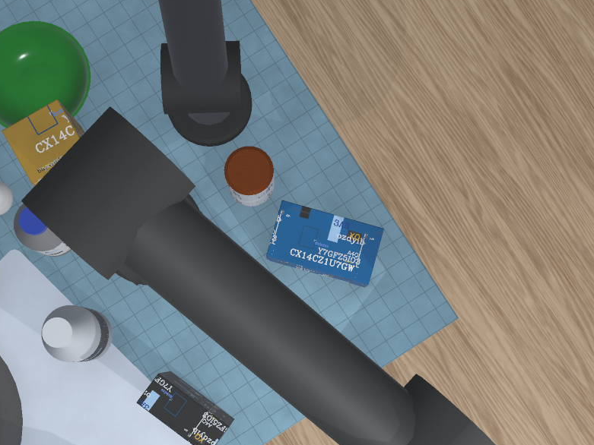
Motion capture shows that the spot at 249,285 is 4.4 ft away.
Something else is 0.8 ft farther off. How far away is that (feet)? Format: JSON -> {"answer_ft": 5.2}
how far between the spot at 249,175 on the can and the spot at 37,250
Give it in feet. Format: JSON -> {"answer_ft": 0.9}
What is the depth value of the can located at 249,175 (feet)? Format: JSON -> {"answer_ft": 5.9}
